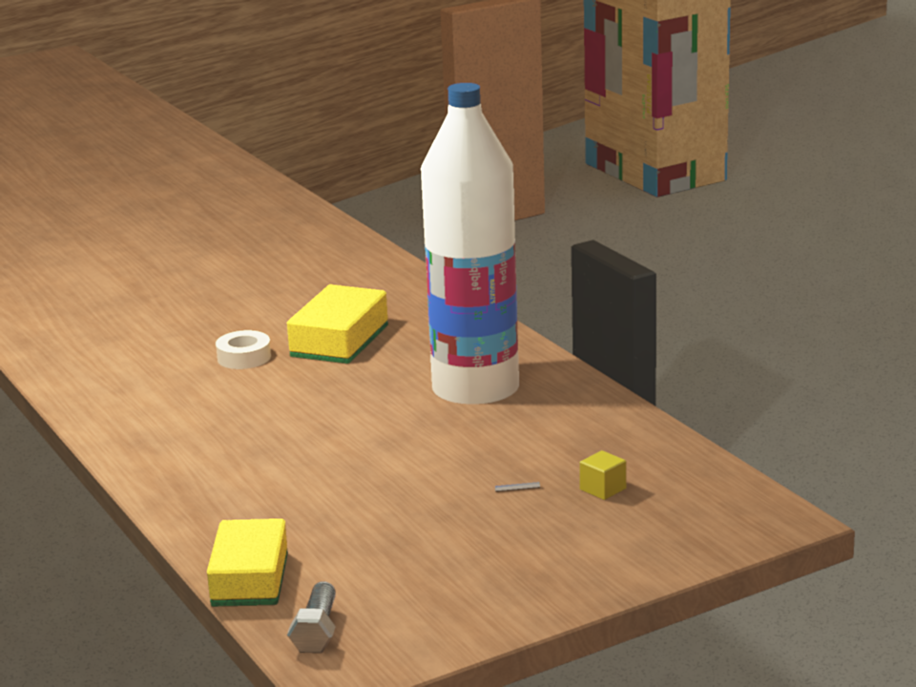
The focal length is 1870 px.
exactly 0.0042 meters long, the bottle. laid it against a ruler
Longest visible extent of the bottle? About 0.32 meters, going by the photo. Is 0.0042 meters a typo?
